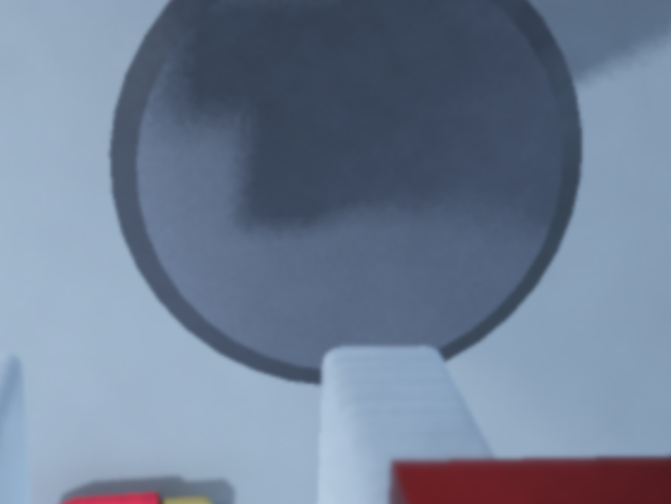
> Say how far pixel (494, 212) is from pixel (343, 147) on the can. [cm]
2.3 cm
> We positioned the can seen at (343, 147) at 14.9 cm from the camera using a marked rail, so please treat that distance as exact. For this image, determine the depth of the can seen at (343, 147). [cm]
14.9 cm
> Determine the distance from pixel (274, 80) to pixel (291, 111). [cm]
0.5 cm
